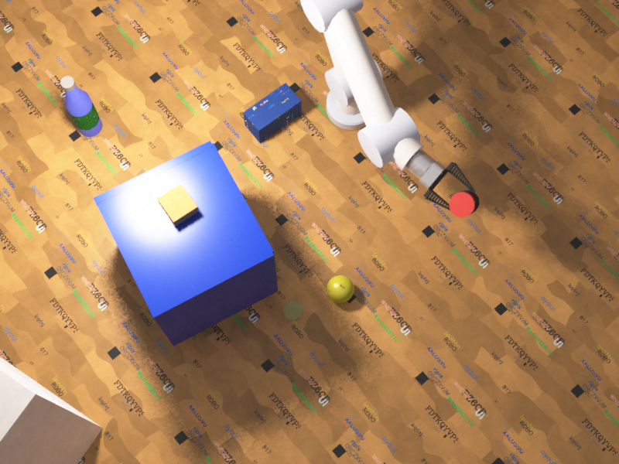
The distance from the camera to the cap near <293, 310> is 2.09 meters.
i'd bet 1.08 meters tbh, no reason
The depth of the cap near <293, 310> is 2.09 meters.
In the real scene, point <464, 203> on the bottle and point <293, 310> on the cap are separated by 0.48 meters, point to point.
